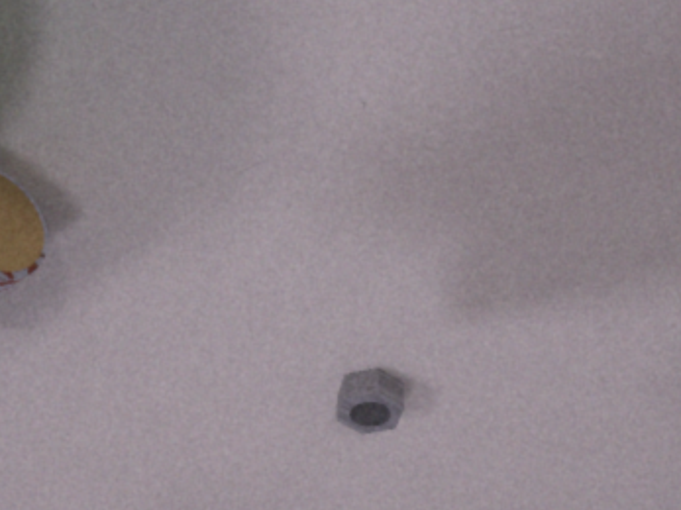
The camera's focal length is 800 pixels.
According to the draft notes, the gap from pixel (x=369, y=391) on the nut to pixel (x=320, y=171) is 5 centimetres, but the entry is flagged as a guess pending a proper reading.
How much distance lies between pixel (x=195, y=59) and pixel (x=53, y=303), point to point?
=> 8 centimetres
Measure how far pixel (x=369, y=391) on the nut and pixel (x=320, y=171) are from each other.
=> 7 centimetres
